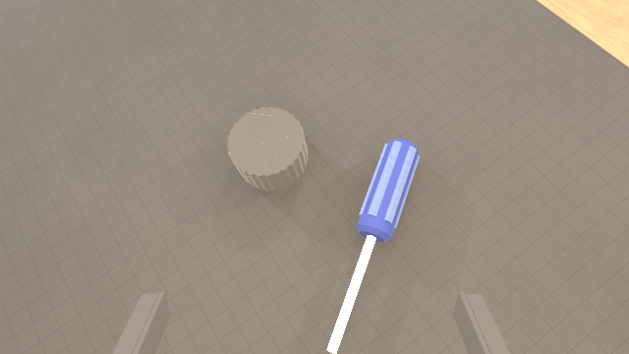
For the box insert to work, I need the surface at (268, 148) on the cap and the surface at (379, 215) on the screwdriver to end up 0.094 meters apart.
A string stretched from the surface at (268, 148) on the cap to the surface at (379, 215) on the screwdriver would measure 0.083 meters.
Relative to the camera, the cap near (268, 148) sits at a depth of 0.257 meters.
